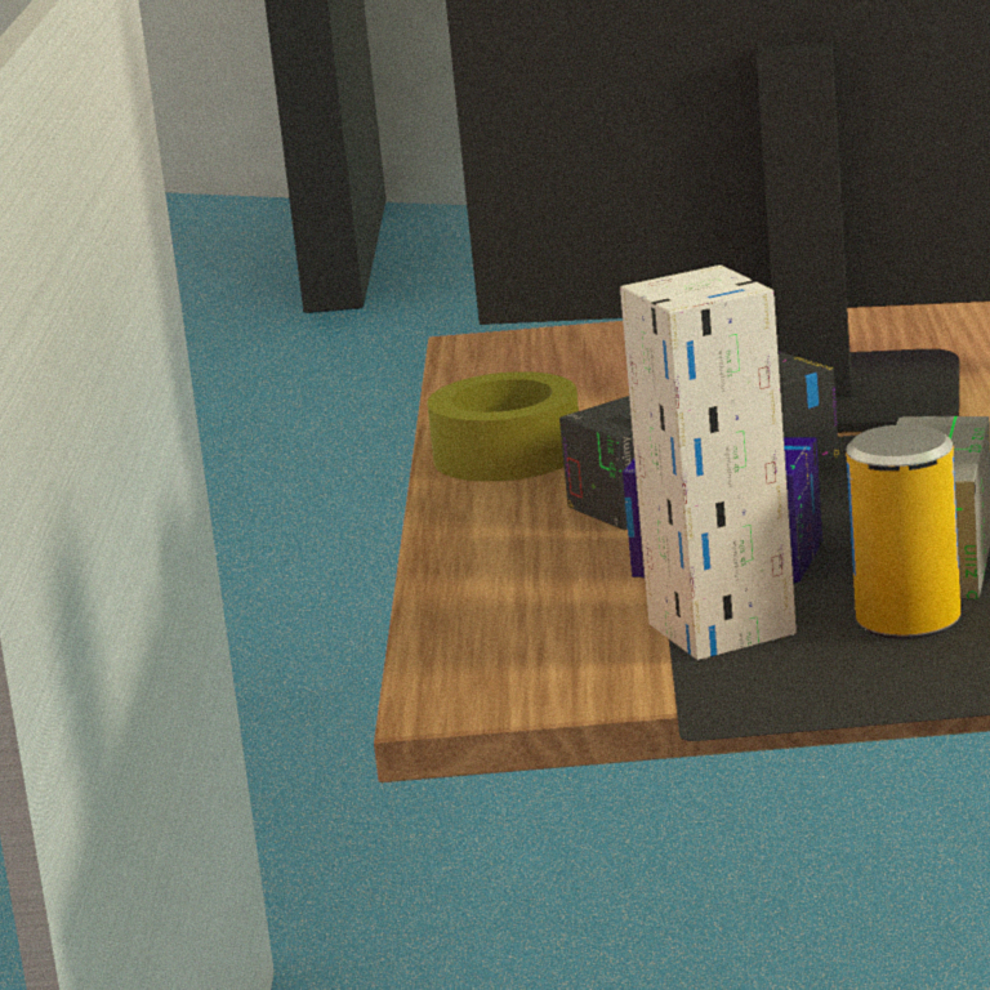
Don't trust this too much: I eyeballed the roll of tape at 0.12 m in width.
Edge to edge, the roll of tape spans 0.1 m.
